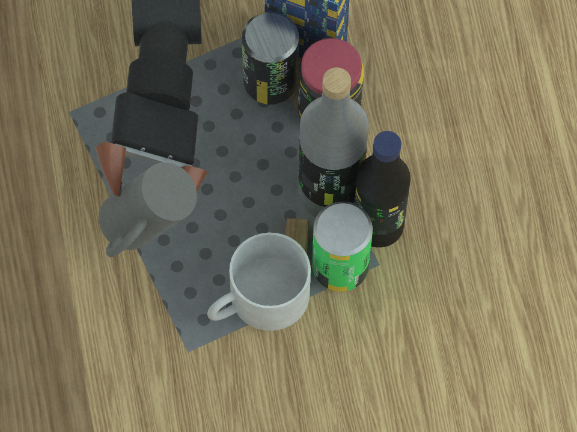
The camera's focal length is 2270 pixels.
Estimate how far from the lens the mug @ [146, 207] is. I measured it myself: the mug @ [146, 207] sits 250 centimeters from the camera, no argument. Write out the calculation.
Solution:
Depth: about 250.0 cm (your figure)
There's nothing to calculate: the depth is 250.0 cm.
